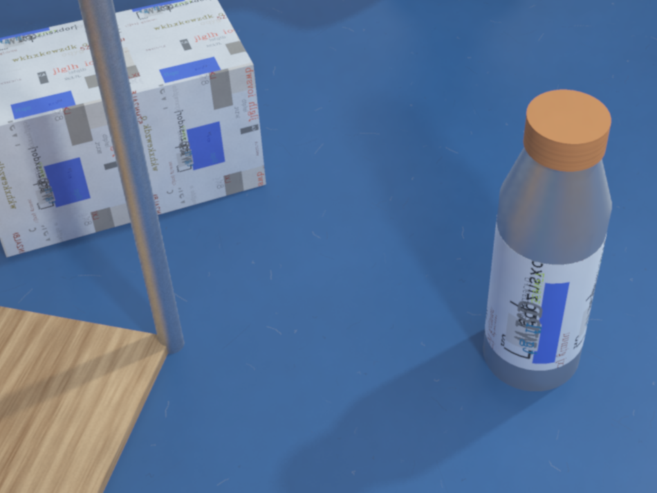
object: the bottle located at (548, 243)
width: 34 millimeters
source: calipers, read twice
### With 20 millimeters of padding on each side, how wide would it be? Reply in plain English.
That would be 74 millimeters.

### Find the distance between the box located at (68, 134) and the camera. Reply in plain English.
The camera depth at the box located at (68, 134) is 386 millimeters.

